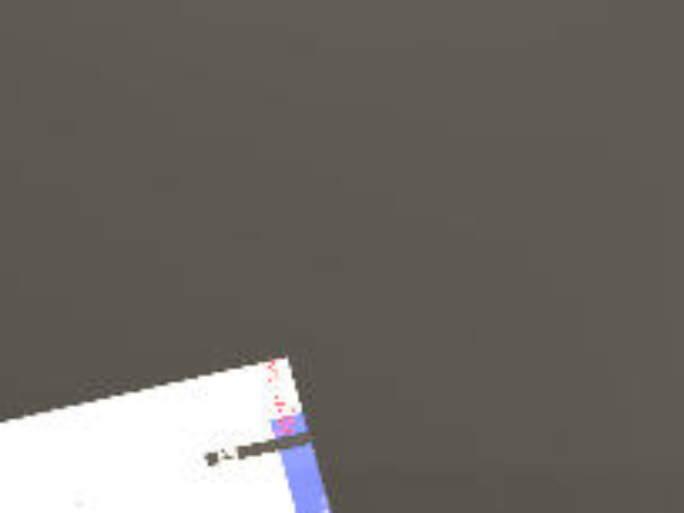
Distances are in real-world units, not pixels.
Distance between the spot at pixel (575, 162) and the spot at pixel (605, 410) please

Just about 3.3 cm.

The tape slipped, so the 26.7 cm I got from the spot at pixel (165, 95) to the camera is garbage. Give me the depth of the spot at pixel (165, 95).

17.5 cm from the camera.

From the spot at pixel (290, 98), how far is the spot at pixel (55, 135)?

I'd say 3 cm.

